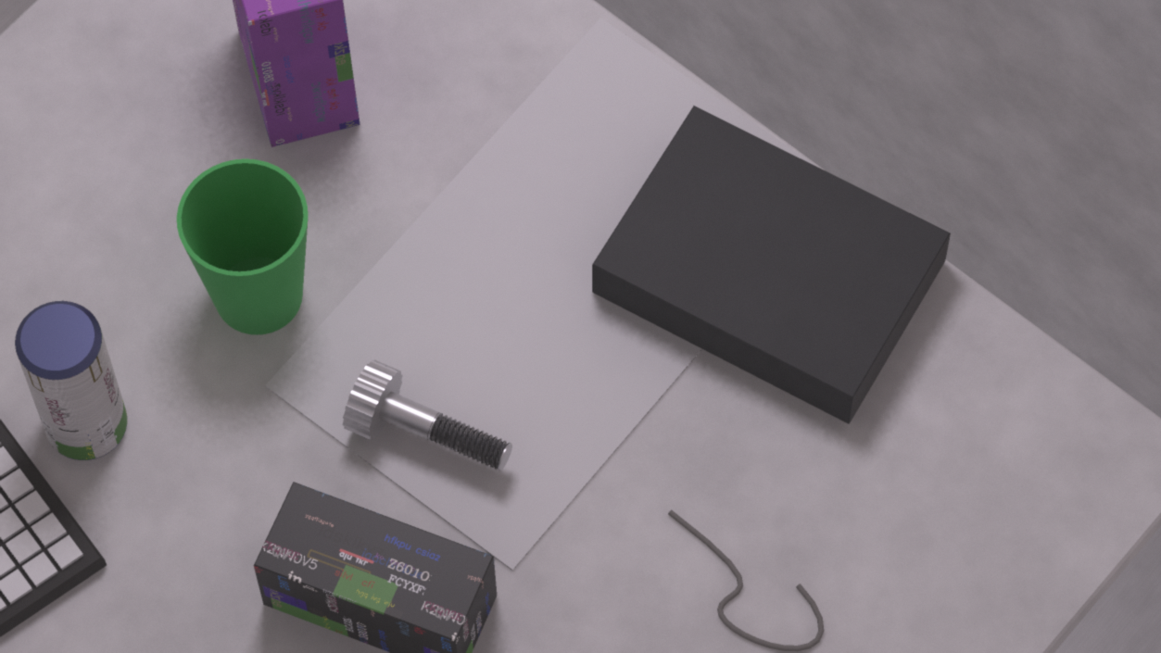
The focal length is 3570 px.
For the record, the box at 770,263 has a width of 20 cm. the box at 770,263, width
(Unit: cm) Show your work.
Real size = 20.0 cm, as given
So the width is 20.0 cm.
